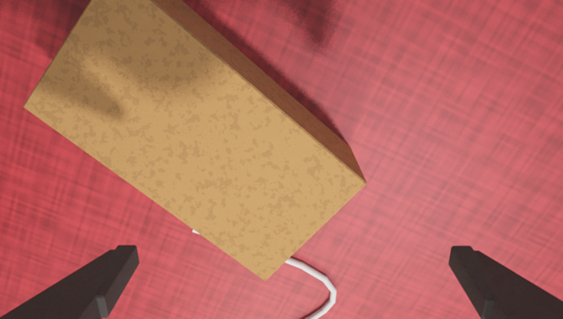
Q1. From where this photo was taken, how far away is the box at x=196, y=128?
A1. Approximately 7.3 in.

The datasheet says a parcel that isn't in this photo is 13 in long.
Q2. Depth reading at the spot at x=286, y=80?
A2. It's 9.1 in away.

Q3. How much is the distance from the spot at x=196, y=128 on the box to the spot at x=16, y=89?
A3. 5.2 in or so.

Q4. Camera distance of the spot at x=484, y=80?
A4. Approximately 9 in.

